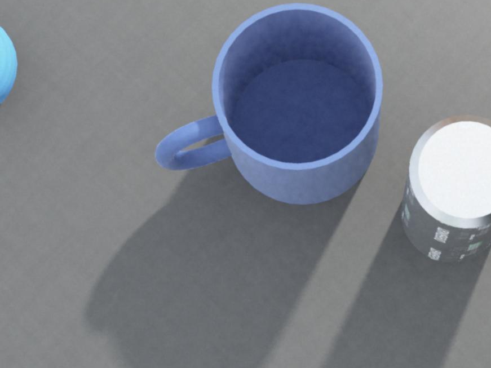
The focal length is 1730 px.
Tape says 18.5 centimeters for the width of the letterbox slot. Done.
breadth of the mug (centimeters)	8.4
